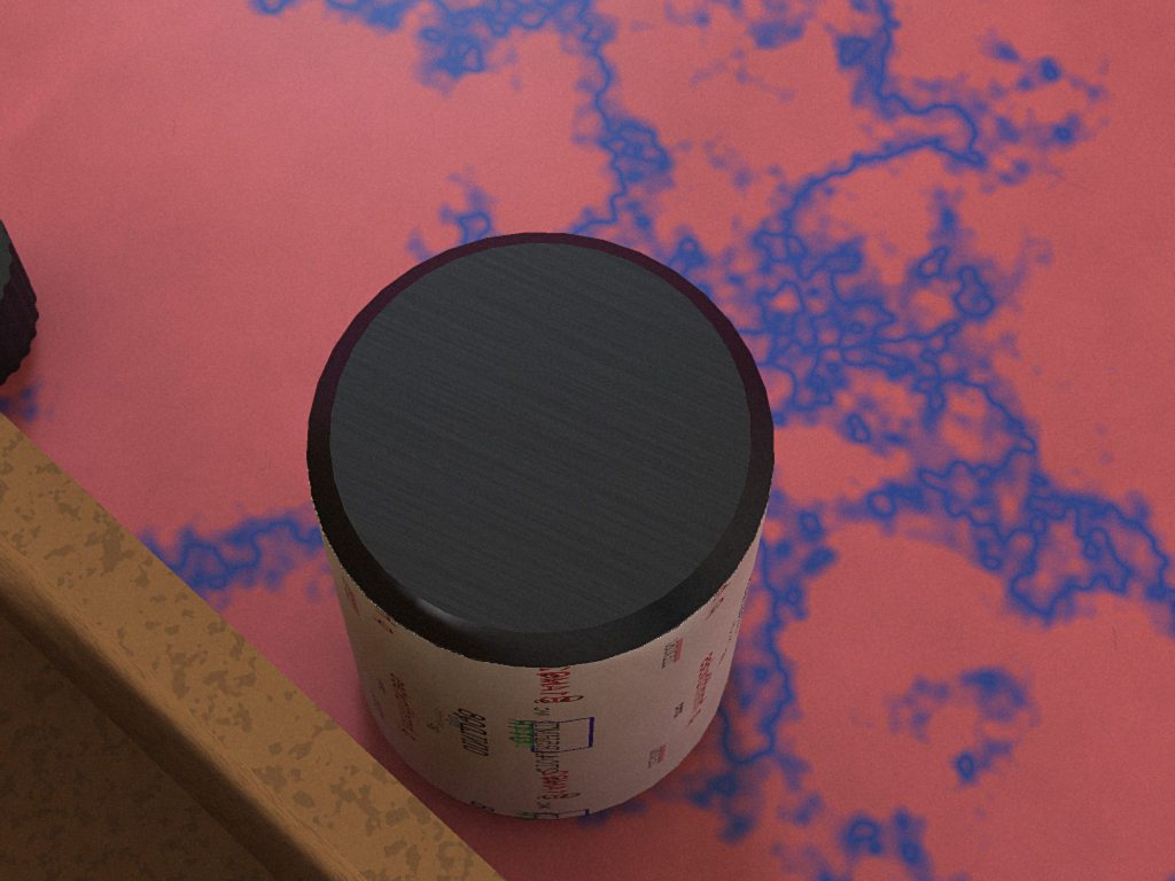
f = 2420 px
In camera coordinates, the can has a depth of 0.373 m.
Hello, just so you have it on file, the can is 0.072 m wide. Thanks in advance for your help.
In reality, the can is 0.072 m wide.
